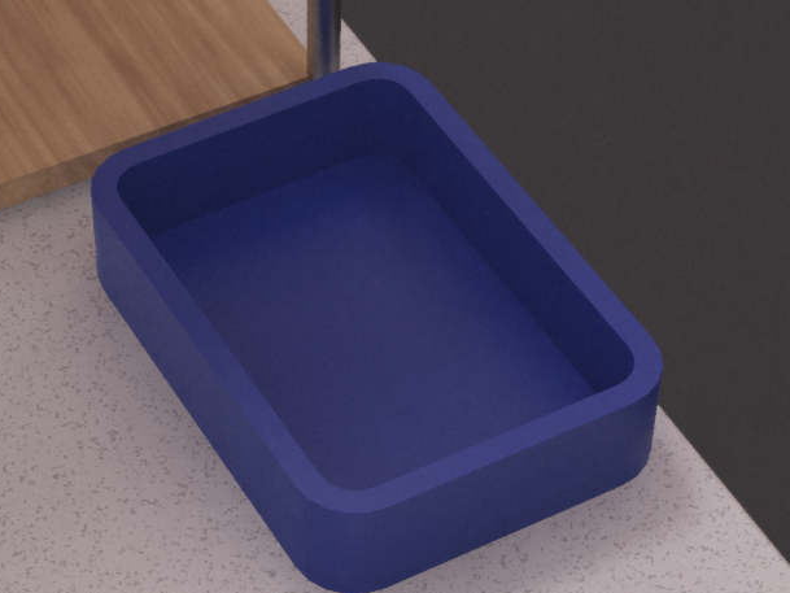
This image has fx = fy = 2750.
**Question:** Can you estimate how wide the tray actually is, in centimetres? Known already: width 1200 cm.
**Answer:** About 10.7 cm, going by the photo. Is 1200 cm a typo?

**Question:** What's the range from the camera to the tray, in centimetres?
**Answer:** Looks like 73.9 cm.

